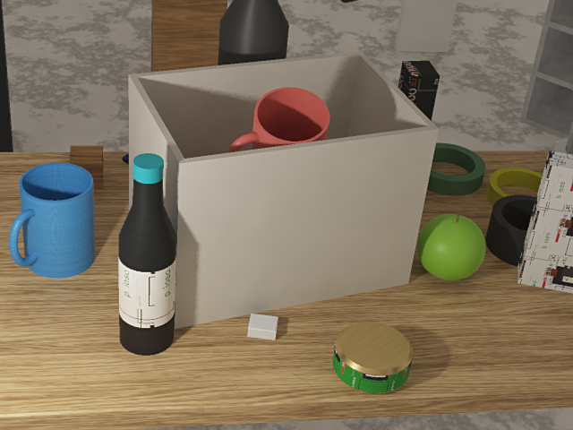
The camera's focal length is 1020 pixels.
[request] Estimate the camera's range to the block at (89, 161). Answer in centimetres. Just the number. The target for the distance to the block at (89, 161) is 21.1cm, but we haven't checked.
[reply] 134.4
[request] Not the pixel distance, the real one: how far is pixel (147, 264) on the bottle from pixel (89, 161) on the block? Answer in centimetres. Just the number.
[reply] 34.7
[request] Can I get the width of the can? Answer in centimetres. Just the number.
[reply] 8.3
